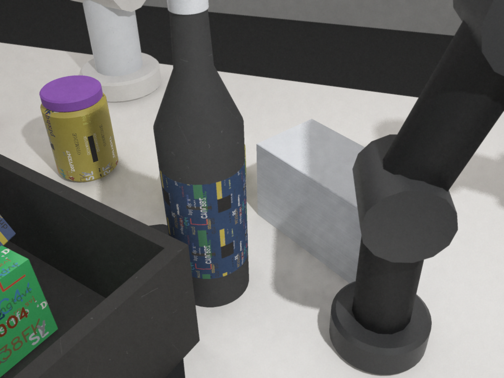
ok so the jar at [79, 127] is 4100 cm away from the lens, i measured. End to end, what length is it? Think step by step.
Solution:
4100 cm can't be right, so I'll go by the picture.
Depth ~ 70.9 cm
Opposite edges: (65, 76), (94, 179)
Size in pixels = sqrt((94 - 65)**2 + (179 - 76)**2) = 107 px
Focal length ~ 560 px
Real size = depth * size in pixels / focal length = 70.9 * 107 / 560 = 13.5 cm
